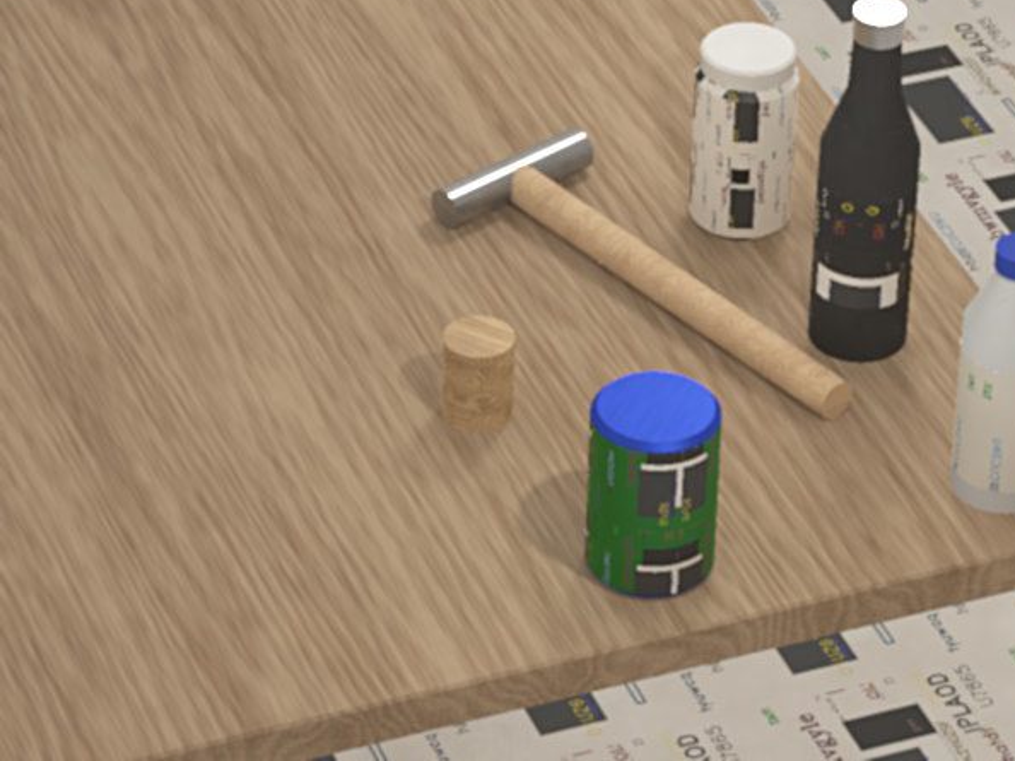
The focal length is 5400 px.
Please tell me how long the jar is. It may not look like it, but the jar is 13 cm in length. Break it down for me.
Real span = 13.0 cm (as stated)
So the length is 13.0 cm.
